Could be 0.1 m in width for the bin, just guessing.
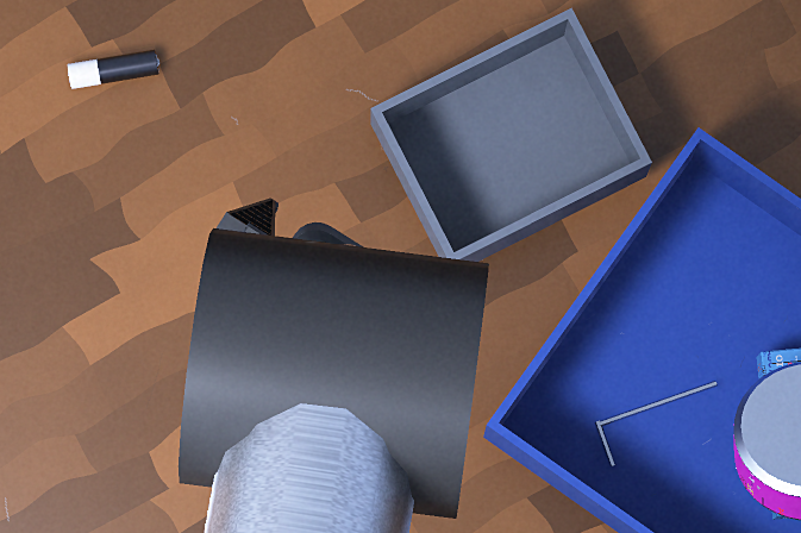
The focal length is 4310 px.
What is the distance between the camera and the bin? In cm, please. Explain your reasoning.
Physical size ≈ 13.0 cm
Endpoints: (407, 193), (613, 89)
Size in pixels = sqrt((613 - 407)^2 + (193 - 89)^2) = 231 px
Distance = focal length * physical size / size in pixels = 4310 * 13.0 / 231 = 242.6 cm
